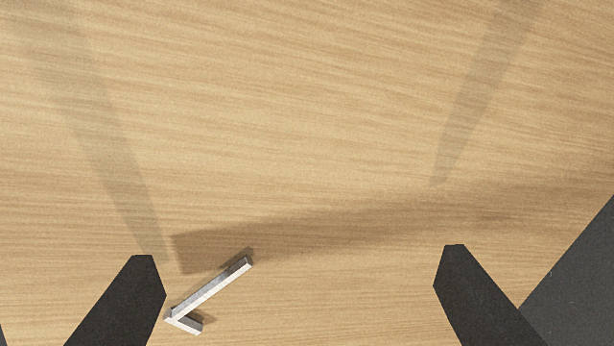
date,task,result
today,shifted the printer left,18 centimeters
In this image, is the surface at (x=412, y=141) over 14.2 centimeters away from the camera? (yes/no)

no

